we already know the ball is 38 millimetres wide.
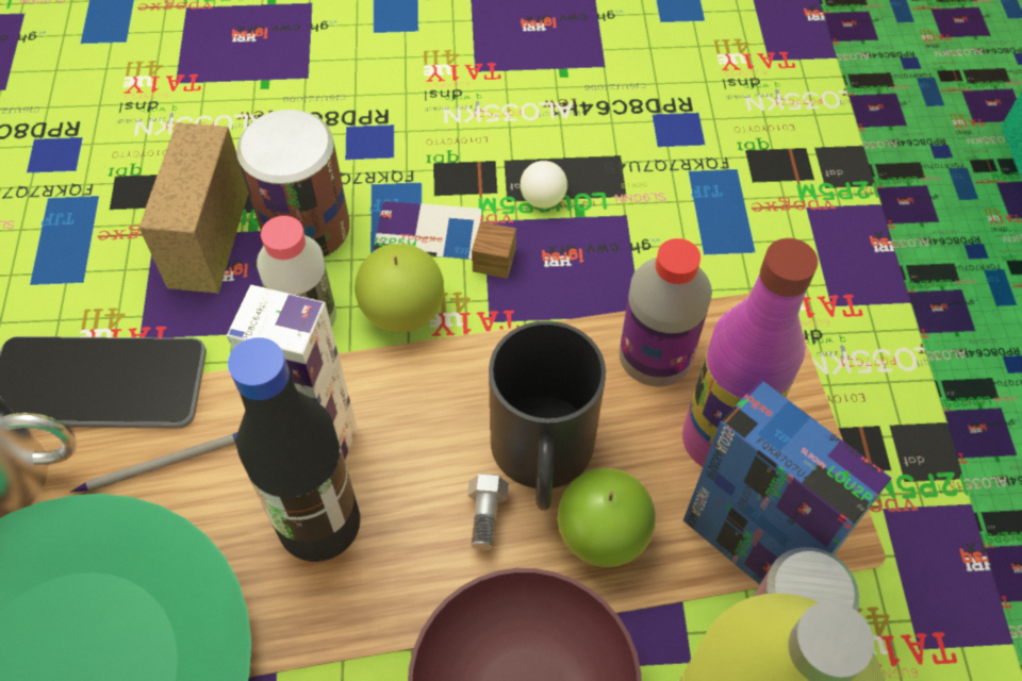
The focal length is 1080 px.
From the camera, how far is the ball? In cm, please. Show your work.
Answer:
True span ≈ 3.8 cm (your figure)
Edge pixels: (527, 200), (560, 168)
Apparent span = √((560 - 527)² + (200 - 168)²) = 46 px
Distance = focal length · true span / apparent span = 1080 · 3.8 / 46 = 89.2 cm
